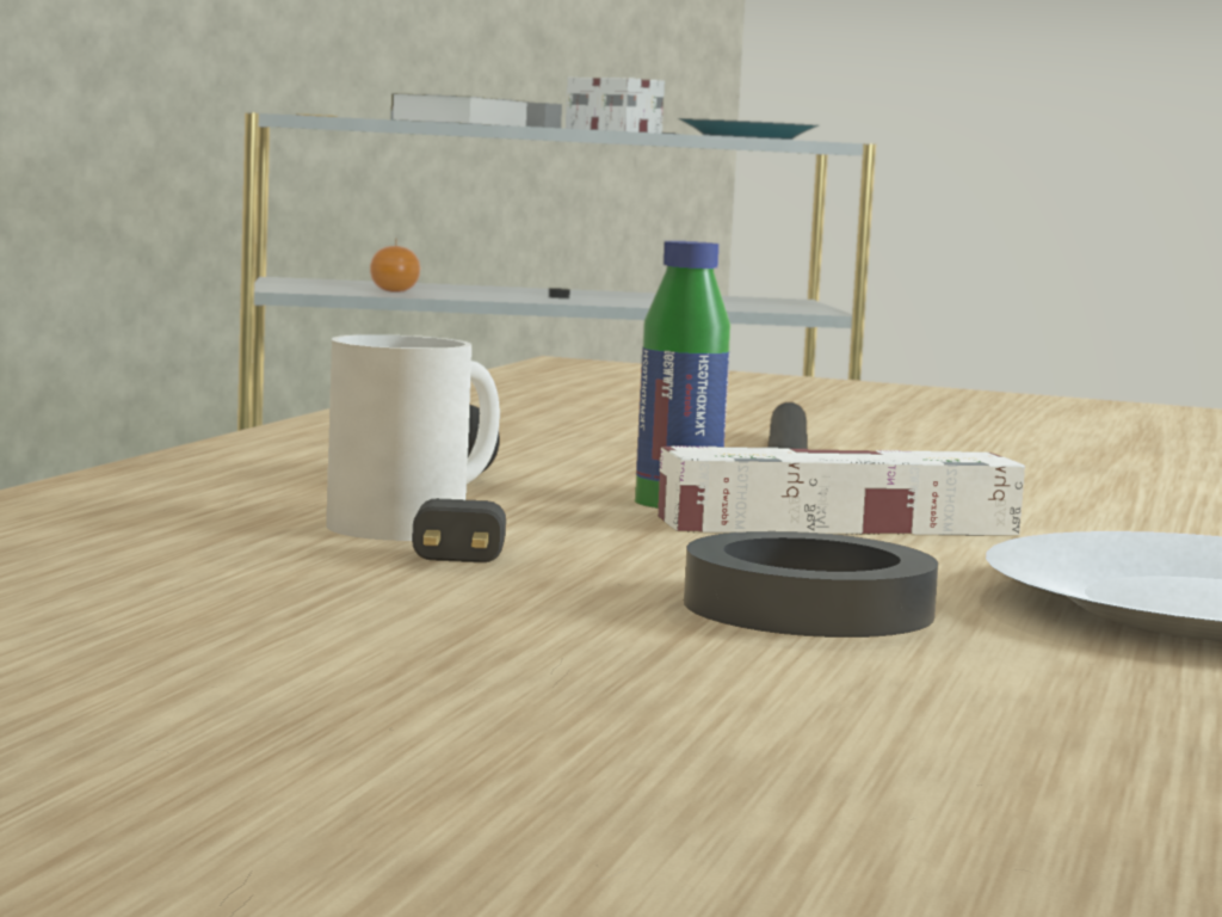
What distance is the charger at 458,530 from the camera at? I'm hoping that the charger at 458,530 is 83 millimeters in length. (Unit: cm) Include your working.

Physical span: about 4.3 cm
Endpoints: (412, 528), (505, 532)
Span in the image = sqrt((505 - 412)^2 + (532 - 528)^2) = 93 px
Focal length: about 2150 px
Distance = focal length * physical span / span in the image = 2150 * 4.3 / 93 = 99.4 cm
